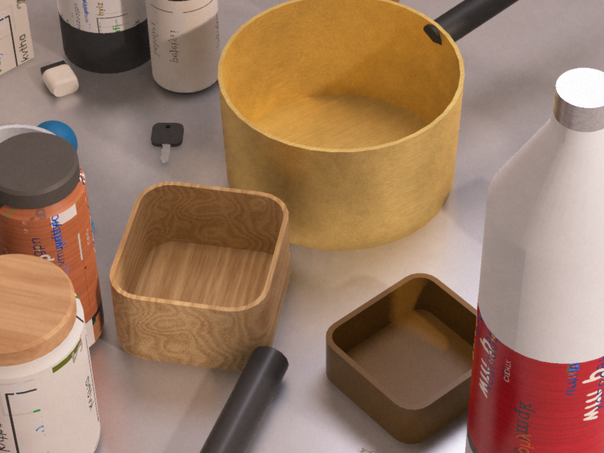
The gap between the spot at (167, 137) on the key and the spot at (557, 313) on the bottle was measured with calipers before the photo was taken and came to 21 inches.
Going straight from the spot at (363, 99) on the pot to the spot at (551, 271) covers 21 inches.
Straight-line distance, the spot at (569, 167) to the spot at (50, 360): 15 inches.
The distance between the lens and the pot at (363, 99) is 60 inches.
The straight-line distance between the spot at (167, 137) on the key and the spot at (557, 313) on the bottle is 21 inches.
